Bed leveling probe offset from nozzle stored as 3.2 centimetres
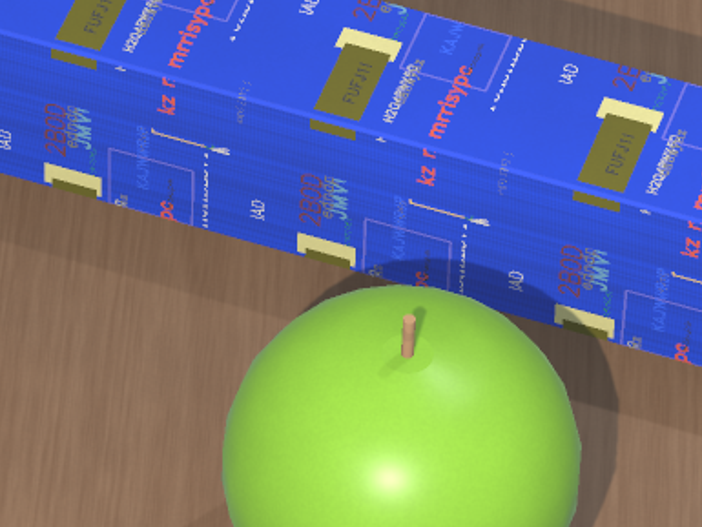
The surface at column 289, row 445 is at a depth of 124 centimetres.
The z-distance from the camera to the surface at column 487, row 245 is 132 centimetres.
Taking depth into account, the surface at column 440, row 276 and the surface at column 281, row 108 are 5 centimetres apart.
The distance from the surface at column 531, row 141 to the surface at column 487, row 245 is 3 centimetres.
